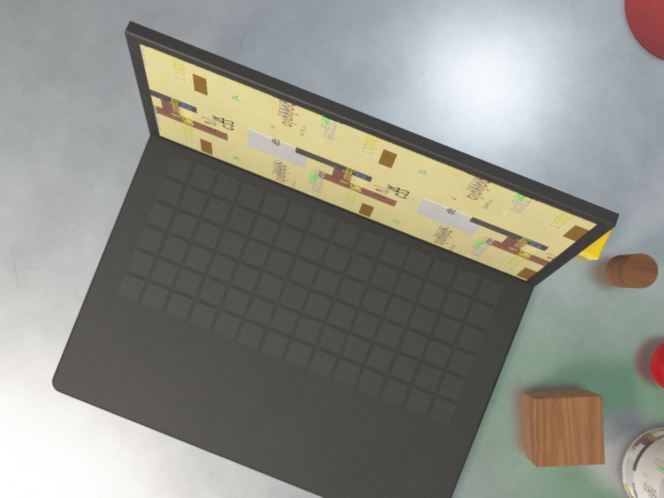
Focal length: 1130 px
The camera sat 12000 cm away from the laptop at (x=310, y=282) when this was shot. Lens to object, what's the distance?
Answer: I think there's been a mix-up: it looks like 83.8 cm, not 12000 cm.
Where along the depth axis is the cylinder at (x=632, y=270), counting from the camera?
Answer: Approximately 79.7 cm.
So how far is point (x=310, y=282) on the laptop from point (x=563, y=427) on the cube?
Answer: Approximately 21 cm.
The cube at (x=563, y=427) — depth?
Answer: Approximately 80 cm.
